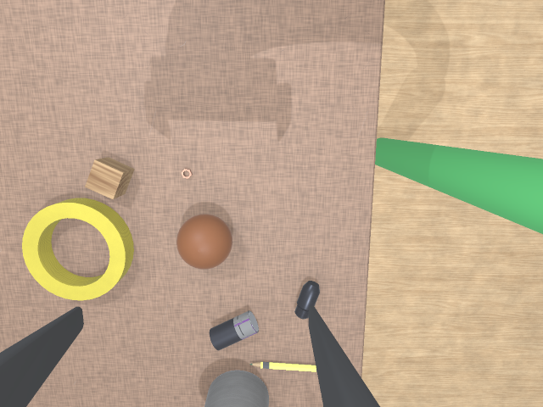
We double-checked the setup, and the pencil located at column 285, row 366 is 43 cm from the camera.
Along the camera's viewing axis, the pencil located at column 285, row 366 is 43 cm out.
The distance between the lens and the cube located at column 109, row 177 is 36.2 cm.
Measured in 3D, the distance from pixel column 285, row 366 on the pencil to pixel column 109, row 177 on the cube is 28.6 cm.
